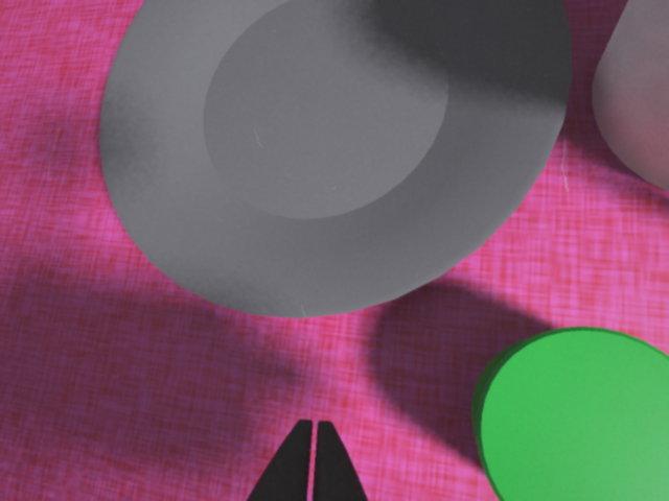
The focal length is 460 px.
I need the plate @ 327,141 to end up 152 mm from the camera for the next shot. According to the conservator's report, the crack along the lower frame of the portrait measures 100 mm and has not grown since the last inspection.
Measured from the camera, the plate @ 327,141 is 198 mm away.
